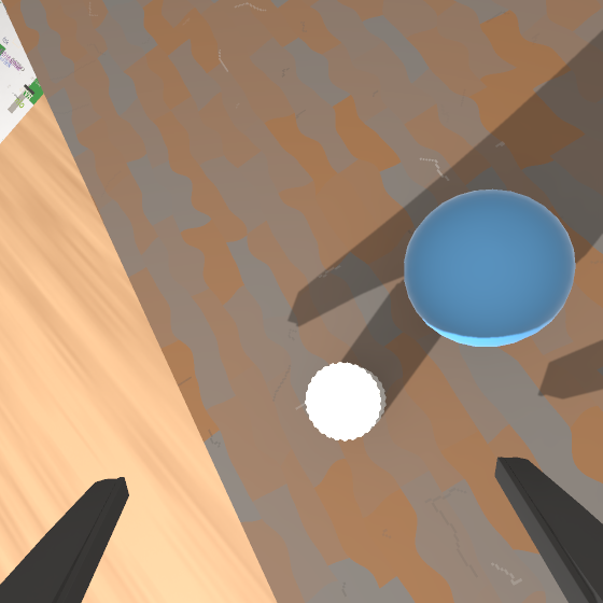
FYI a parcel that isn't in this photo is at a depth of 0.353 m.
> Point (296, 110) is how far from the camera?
0.167 m
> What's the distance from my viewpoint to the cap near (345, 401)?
0.117 m
